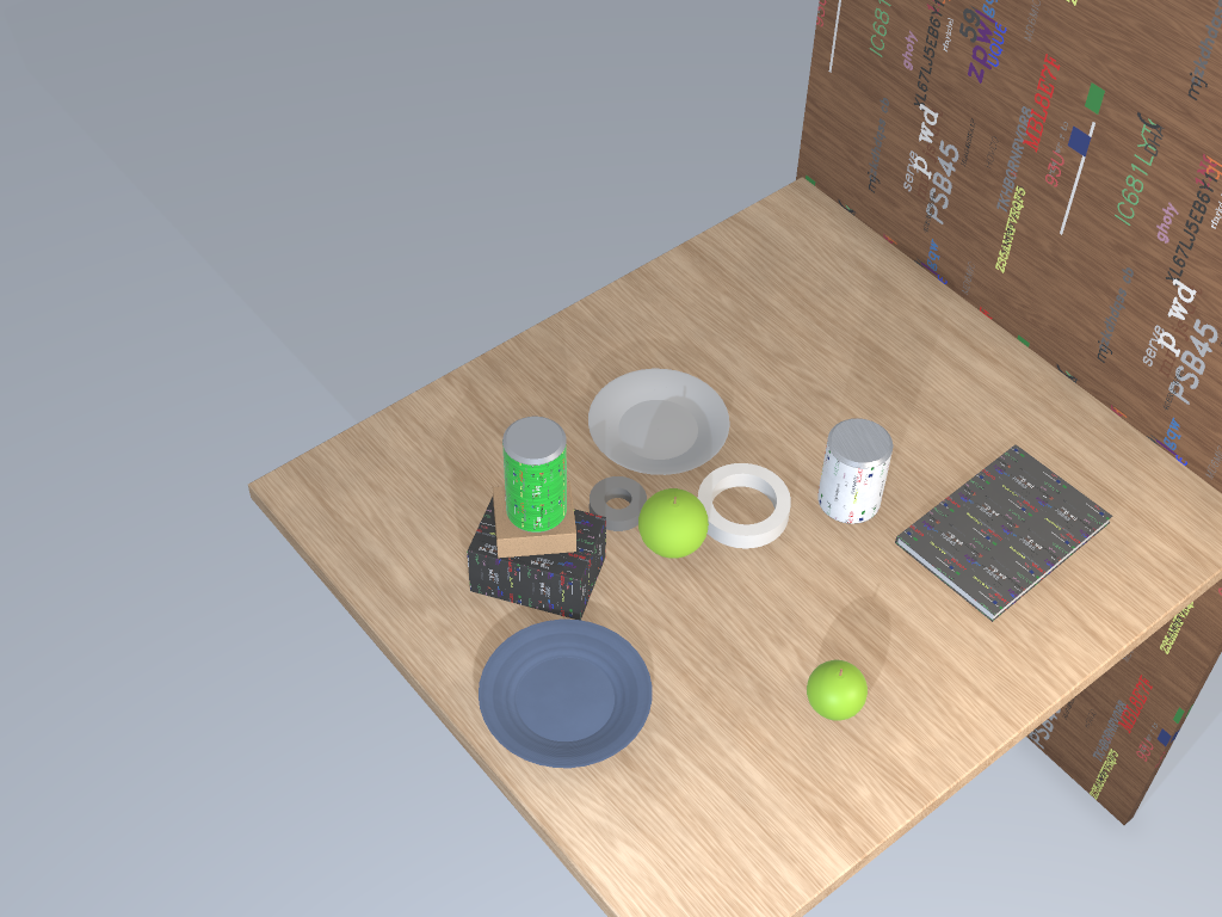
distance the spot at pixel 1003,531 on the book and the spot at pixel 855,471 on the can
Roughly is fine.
About 0.2 m apart.

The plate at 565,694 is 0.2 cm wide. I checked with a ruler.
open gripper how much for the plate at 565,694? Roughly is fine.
That 0.2 cm doesn't fit this picture. I'd estimate 0.2 m.

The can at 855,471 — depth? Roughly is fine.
About 1.9 m from the camera.

